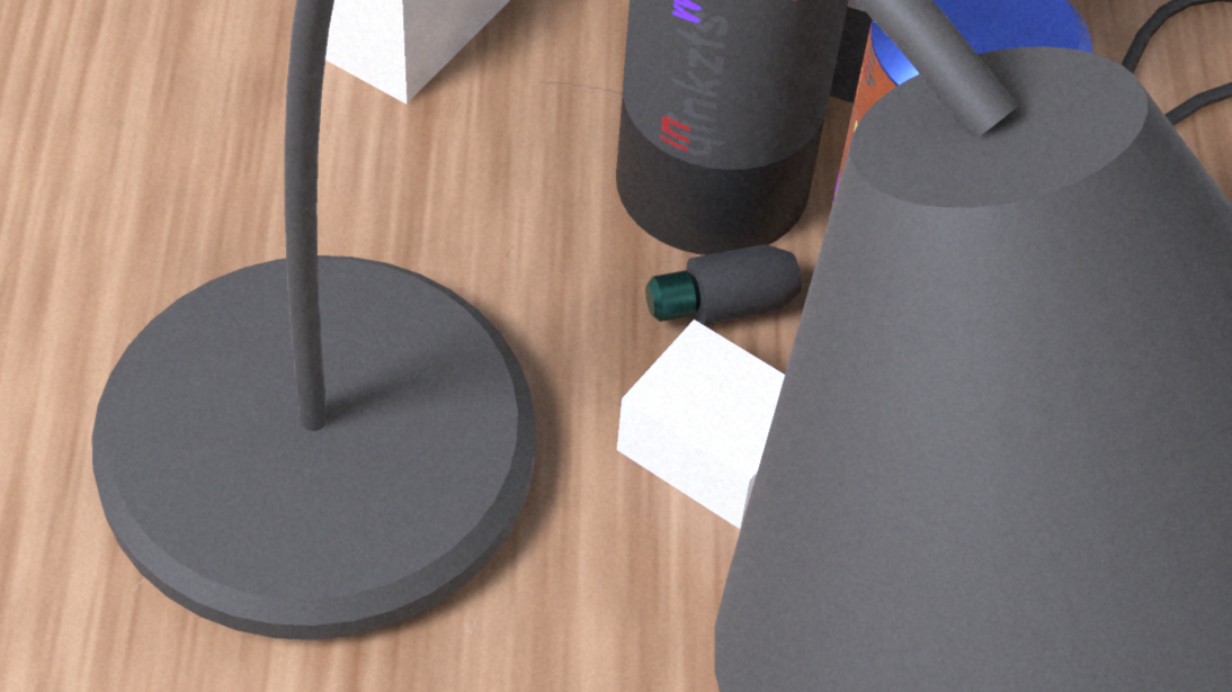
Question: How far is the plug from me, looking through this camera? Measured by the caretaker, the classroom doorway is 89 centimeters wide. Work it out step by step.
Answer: True size ≈ 4.6 cm
Opposite edges: (646, 300), (800, 272)
Size in the image = √((800 − 646)² + (300 − 272)²) = 157 px
Focal length ≈ 2100 px
Depth = focal length × true size ÷ size in the image = 2100 × 4.6 ÷ 157 = 61.5 cm
